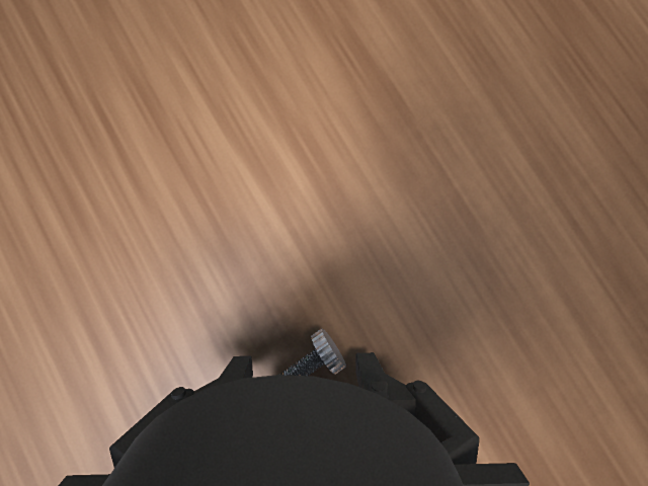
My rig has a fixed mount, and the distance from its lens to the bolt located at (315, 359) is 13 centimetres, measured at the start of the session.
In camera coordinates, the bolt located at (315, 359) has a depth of 13 centimetres.
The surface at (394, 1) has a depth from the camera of 16 centimetres.
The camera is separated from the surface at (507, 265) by 15 centimetres.
